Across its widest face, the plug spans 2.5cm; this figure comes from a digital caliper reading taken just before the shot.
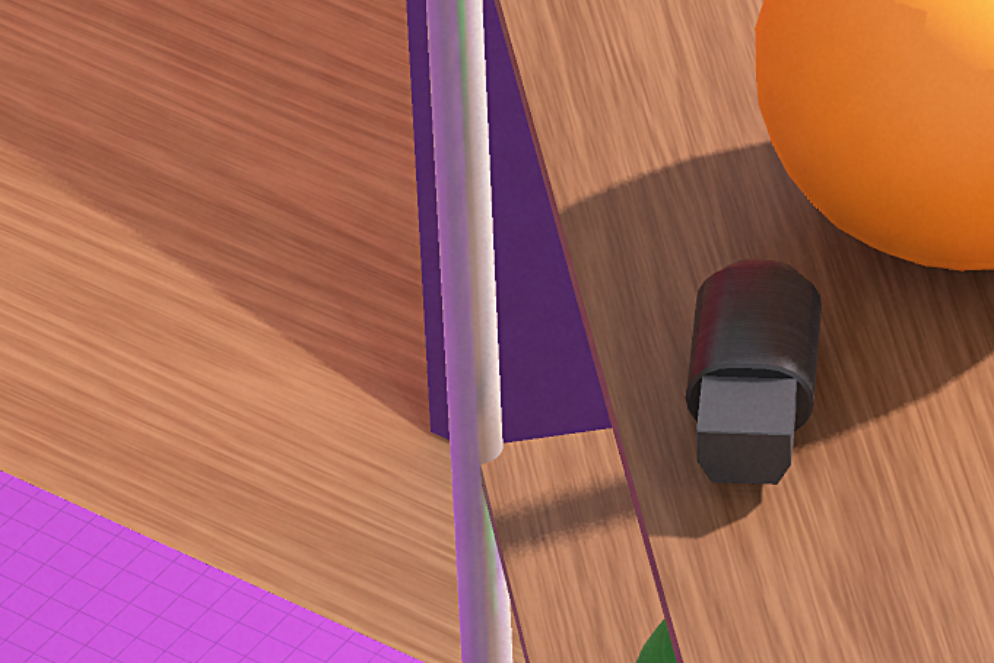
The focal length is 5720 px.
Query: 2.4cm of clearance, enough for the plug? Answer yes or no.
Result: no
